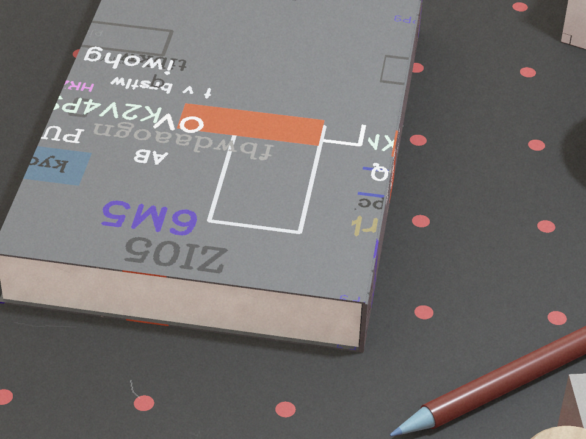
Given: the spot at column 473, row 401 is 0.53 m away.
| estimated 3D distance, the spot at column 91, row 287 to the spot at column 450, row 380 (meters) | 0.133 |
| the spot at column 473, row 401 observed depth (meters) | 0.53 |
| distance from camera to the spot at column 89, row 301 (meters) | 0.562 |
